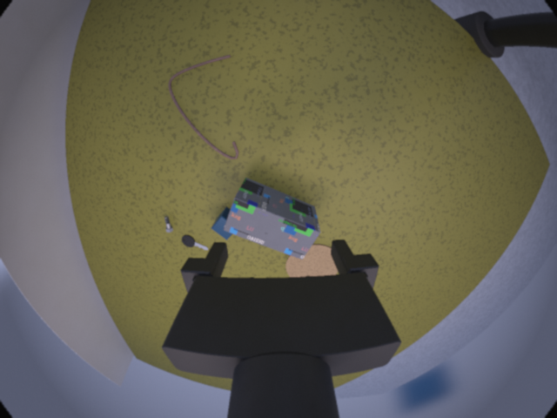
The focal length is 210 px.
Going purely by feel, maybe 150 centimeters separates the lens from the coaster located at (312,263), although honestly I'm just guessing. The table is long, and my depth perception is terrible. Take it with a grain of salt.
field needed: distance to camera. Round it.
Approx. 37 centimeters.

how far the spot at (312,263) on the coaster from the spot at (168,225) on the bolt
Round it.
Approx. 27 centimeters.

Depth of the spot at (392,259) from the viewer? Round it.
Approx. 37 centimeters.

